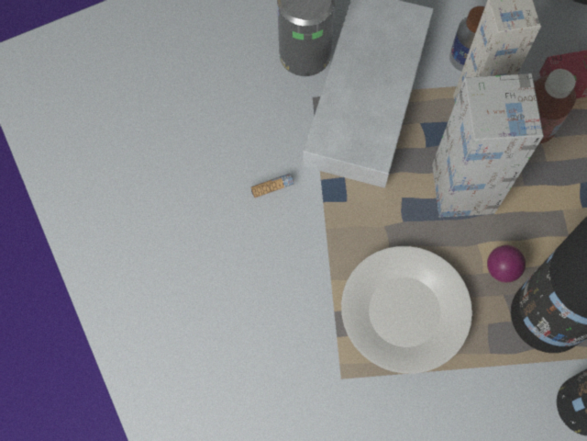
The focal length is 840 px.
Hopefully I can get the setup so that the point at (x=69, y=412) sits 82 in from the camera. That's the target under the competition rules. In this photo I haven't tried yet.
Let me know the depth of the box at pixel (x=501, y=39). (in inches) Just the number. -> 33.6
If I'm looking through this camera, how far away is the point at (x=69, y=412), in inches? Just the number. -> 69.9
